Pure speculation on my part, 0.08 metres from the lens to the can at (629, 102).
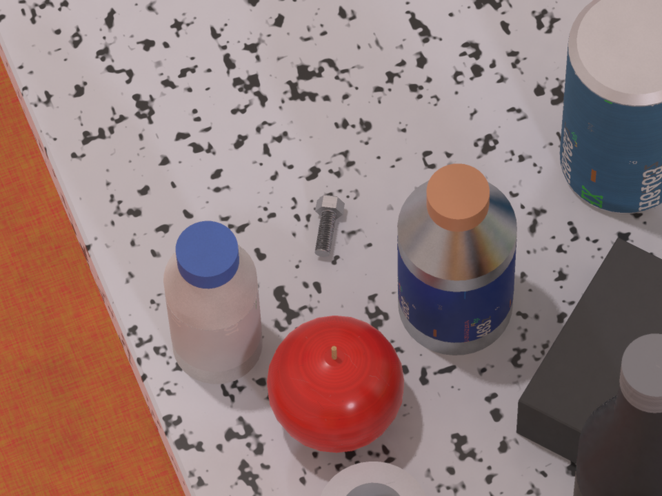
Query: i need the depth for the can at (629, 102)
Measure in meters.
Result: 1.76 metres
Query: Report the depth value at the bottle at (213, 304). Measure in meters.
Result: 1.75 metres
